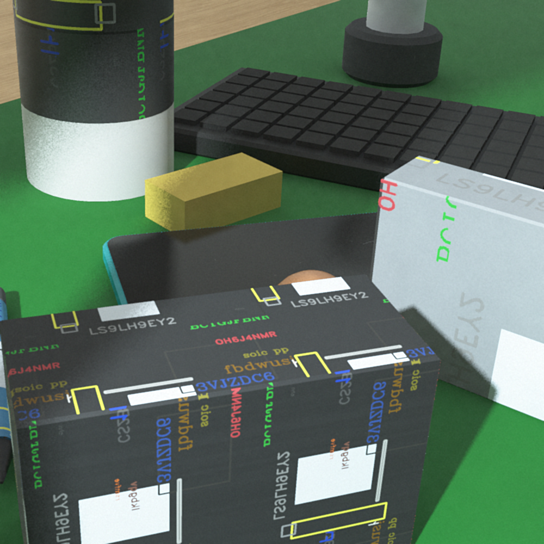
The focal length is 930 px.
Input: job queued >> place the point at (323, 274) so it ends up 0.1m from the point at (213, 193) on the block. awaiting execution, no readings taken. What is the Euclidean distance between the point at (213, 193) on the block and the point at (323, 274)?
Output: 0.11m.
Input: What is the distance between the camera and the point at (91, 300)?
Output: 0.37m.
